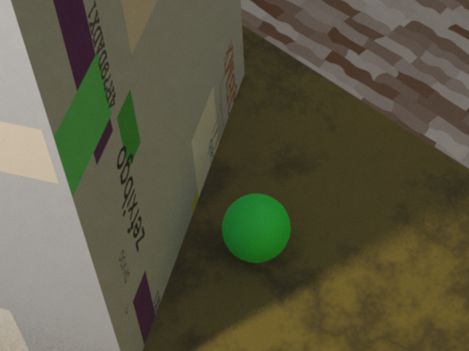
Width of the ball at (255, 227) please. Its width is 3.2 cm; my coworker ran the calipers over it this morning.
3.2 cm
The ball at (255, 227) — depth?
The camera is 44.8 cm from the ball at (255, 227).
